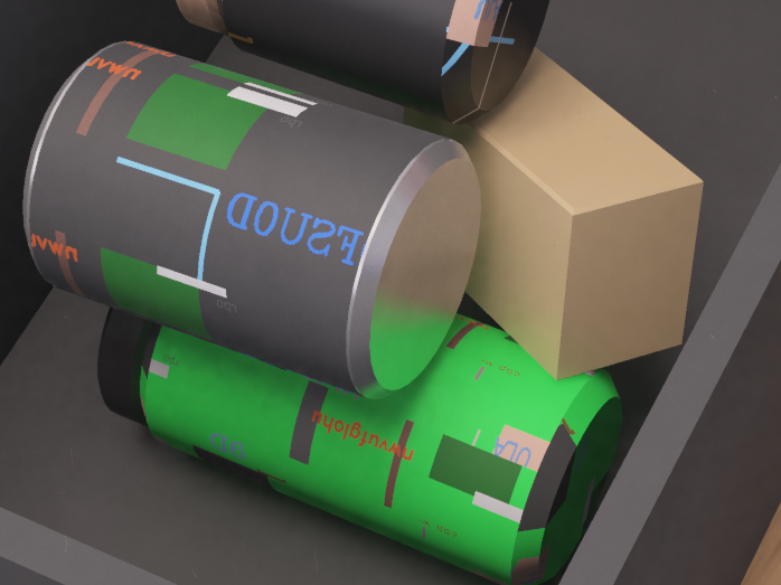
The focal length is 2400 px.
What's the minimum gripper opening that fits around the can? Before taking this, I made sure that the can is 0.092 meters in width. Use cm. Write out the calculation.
Real size = 9.2 cm, as given
Answer: 9.2 cm
